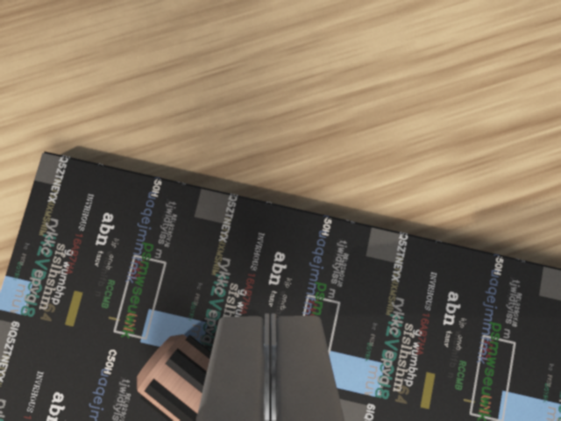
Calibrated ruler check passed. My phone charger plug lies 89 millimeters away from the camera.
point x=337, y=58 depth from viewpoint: 176 millimeters
